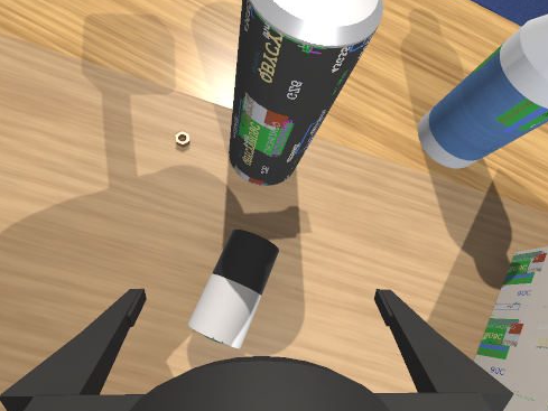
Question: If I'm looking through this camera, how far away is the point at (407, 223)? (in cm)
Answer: about 23.4 cm

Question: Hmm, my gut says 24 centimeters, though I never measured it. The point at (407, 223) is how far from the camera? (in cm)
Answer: about 23.4 cm

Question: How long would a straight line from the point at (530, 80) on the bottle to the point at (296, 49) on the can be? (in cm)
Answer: about 16.3 cm

